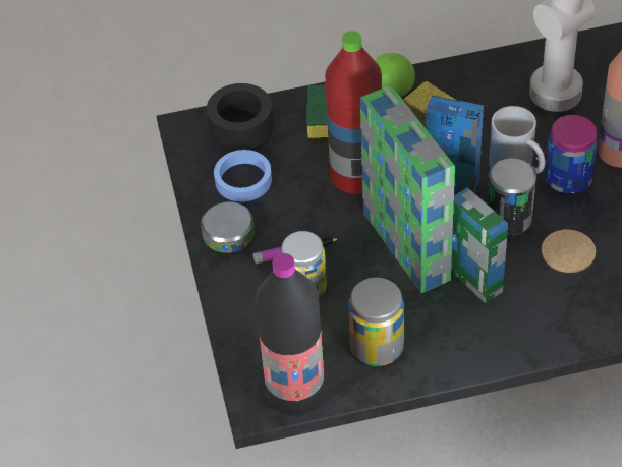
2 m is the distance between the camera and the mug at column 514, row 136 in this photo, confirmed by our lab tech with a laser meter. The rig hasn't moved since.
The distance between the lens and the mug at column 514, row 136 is 2 m.
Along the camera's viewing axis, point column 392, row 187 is 1.9 m out.
